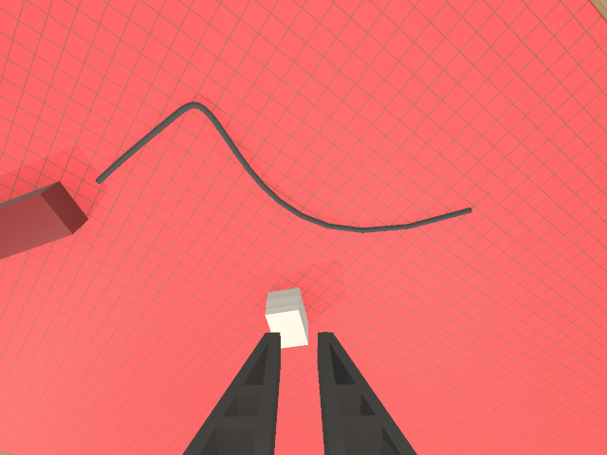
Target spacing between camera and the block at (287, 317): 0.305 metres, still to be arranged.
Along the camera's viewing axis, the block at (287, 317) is 0.373 metres out.
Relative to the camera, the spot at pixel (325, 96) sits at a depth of 0.295 metres.
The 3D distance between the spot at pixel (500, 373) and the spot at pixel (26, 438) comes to 0.701 metres.
